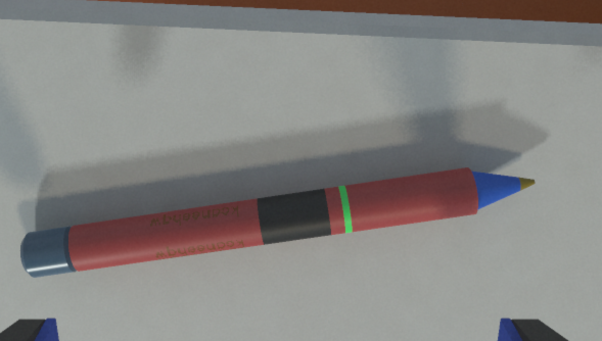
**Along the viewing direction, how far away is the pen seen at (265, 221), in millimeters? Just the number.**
135

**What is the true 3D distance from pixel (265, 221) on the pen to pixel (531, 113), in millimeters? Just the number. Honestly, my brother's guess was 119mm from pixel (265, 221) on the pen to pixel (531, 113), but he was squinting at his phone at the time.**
58

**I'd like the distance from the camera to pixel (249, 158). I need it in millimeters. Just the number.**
141

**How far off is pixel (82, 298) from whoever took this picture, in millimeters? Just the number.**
149

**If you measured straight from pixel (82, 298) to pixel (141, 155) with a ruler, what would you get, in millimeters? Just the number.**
36

